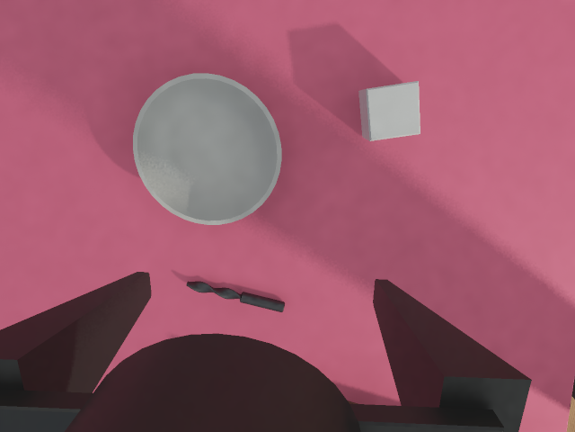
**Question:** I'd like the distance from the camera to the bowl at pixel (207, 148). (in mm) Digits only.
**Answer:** 245

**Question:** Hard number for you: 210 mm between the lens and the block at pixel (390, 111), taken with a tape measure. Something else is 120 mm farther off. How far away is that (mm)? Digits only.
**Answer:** 330

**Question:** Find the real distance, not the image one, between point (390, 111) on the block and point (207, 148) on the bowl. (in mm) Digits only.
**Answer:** 125

